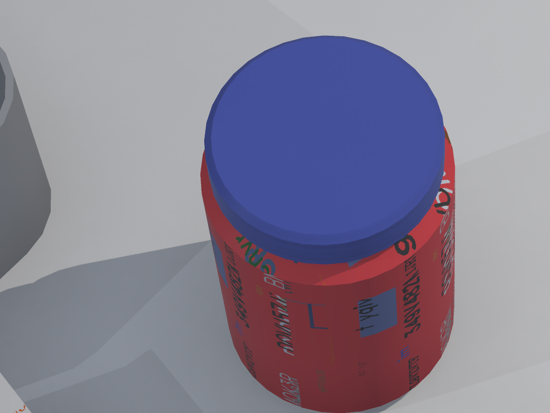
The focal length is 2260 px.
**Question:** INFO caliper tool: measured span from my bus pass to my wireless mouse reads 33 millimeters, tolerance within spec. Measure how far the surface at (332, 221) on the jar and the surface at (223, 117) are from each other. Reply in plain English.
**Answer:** I get 43 millimeters.

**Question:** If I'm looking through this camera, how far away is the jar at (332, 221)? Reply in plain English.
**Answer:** 580 millimeters from the camera.

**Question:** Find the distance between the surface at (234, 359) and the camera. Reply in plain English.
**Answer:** Maybe 687 millimeters.

